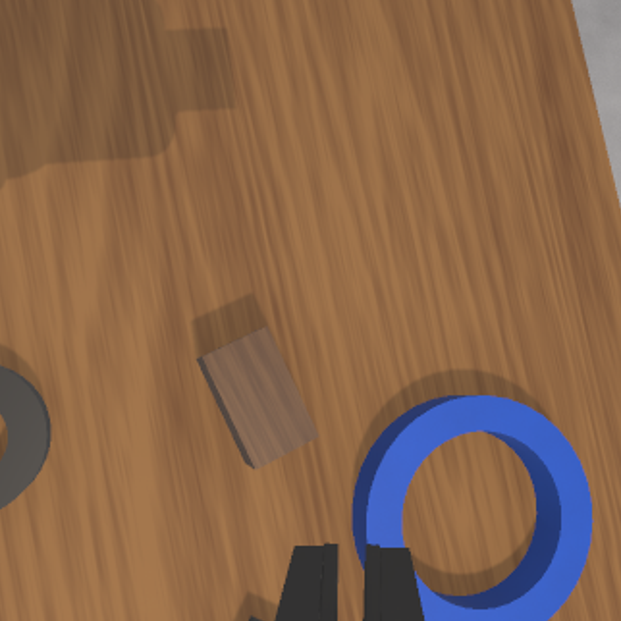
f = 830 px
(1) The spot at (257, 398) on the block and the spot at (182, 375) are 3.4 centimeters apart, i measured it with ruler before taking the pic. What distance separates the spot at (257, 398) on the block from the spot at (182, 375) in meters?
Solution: 0.034 meters
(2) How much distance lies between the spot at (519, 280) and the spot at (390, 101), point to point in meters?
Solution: 0.085 meters
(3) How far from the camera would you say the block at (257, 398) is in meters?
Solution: 0.266 meters
